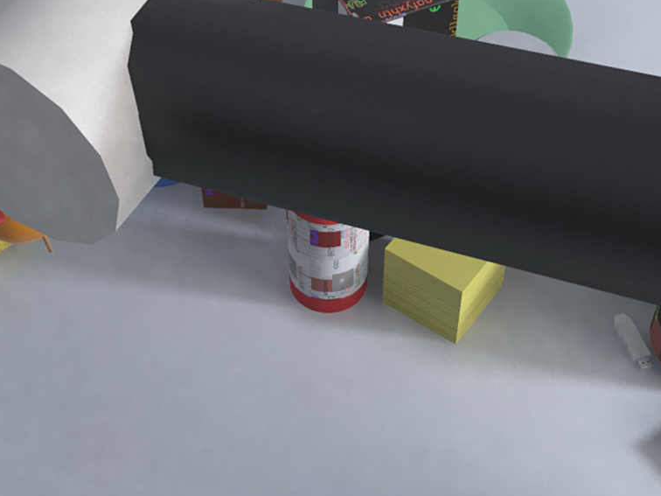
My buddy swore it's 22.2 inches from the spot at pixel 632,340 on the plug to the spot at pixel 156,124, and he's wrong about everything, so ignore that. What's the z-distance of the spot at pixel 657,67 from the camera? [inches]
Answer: roughly 40 inches
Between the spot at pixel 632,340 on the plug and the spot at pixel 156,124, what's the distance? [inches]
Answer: roughly 18 inches
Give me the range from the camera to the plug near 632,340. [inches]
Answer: roughly 33.6 inches
